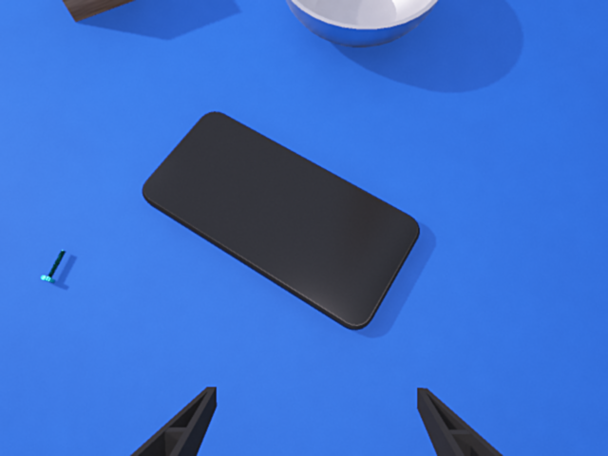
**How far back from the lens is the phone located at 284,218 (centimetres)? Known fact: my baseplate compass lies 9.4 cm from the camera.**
24.4 cm.

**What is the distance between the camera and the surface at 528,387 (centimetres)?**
21.7 cm.

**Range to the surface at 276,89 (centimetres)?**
28.8 cm.

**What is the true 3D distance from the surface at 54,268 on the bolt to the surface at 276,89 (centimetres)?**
17.9 cm.

